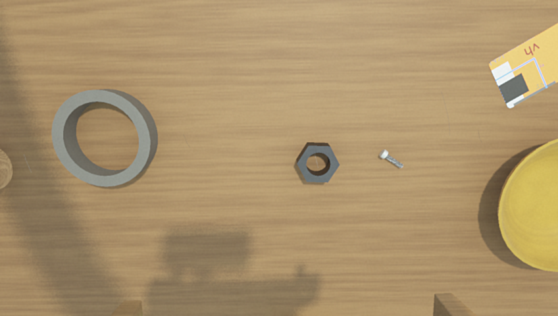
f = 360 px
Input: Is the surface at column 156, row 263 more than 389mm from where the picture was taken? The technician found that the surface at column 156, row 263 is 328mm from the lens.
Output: no
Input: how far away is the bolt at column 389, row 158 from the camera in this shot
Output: Along the camera's viewing axis, the bolt at column 389, row 158 is 300mm out.
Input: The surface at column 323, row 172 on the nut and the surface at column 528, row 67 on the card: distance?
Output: Taking depth into account, the surface at column 323, row 172 on the nut and the surface at column 528, row 67 on the card are 184mm apart.
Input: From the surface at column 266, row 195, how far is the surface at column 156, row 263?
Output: As the crow flies, the surface at column 266, row 195 to the surface at column 156, row 263 is 120mm.
